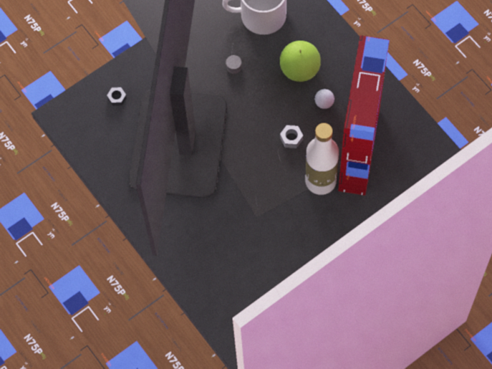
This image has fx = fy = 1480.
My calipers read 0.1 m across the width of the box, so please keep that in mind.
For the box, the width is 0.1 m.
